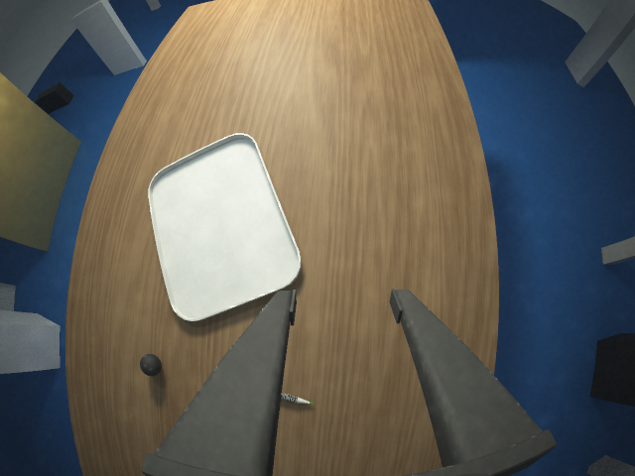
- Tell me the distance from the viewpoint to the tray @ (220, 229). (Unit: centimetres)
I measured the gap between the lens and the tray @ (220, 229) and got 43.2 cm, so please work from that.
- 43.2 cm
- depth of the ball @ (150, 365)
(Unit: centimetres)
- Approx. 34.6 cm
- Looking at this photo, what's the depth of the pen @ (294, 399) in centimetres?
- Approx. 35.4 cm
